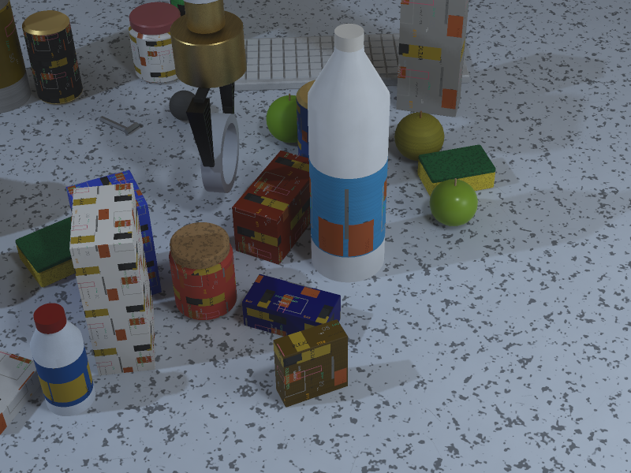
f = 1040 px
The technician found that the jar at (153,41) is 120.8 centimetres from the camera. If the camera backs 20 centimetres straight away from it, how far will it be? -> 140.8 centimetres
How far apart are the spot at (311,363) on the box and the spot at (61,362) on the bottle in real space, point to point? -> 20.1 centimetres
